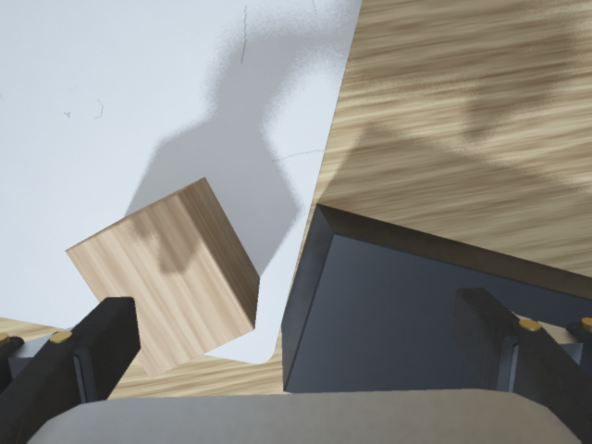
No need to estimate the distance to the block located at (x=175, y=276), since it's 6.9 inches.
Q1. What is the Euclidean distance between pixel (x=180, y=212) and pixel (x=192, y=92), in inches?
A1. 3.5 inches

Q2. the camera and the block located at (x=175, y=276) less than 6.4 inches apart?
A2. No

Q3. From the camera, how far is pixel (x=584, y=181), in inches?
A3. 9.8 inches

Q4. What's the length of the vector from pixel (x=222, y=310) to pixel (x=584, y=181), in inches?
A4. 9.3 inches

